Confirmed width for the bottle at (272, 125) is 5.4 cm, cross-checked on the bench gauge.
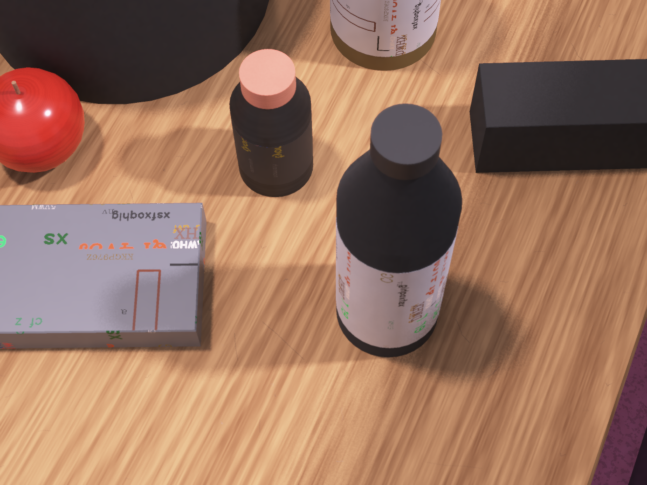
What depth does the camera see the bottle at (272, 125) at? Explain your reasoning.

True size ≈ 5.4 cm (from the question)
Edge pixels: (232, 125), (311, 120)
Size in pixels = √((311 - 232)² + (125 - 120)²) = 79 px
Focal length ≈ 1080 px
Depth = focal length · true size / size in pixels = 1080 · 5.4 / 79 = 73.8 cm
